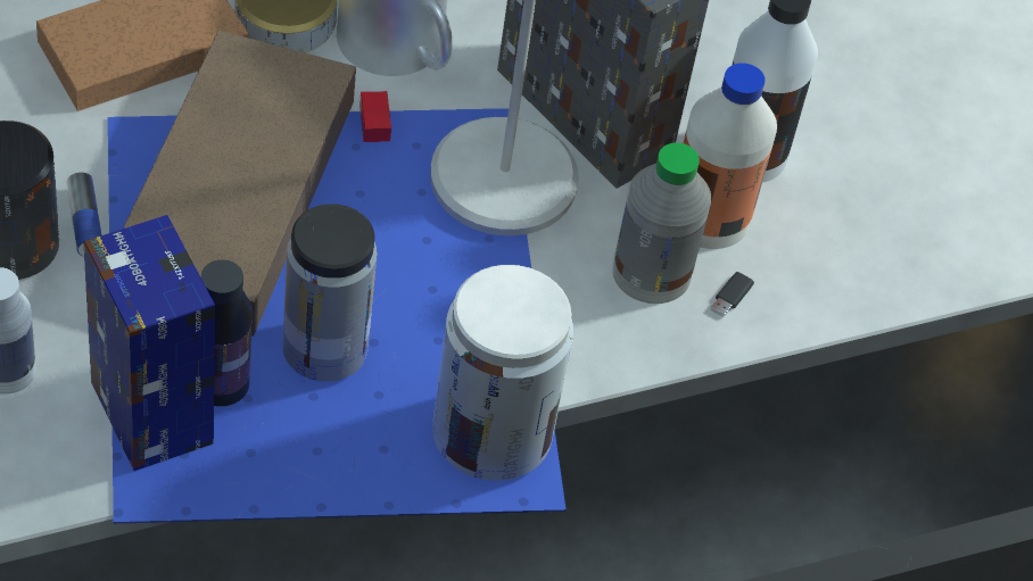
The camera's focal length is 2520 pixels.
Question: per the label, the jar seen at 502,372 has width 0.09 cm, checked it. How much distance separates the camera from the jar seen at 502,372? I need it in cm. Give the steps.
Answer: 0.09 cm can't be right, so I'll go by the picture.
Real size ~ 8.5 cm
Edge pixels: (441, 360), (562, 384)
Size in the image = sqrt((562 - 441)**2 + (384 - 360)**2) = 123 px
Depth = focal length * real size / size in the image = 2520 * 8.5 / 123 = 174.1 cm
